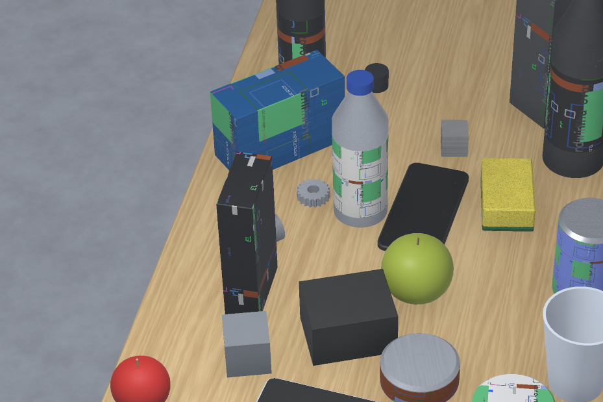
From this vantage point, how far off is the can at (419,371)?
Depth: 1.88 meters.
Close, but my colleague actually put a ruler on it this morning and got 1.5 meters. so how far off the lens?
No need to estimate: it's 1.5 meters.
